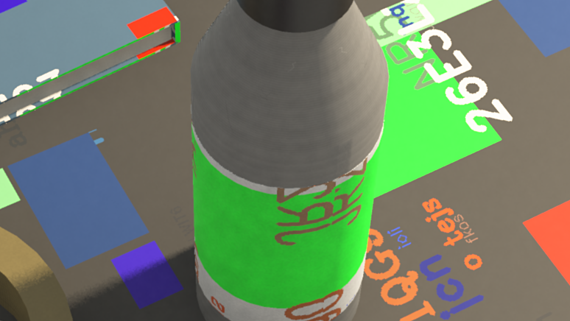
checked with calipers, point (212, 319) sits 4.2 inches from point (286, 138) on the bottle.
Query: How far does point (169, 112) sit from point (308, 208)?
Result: 5.1 inches
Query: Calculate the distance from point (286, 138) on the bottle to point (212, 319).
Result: 4.2 inches
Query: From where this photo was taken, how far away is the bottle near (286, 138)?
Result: 16 inches
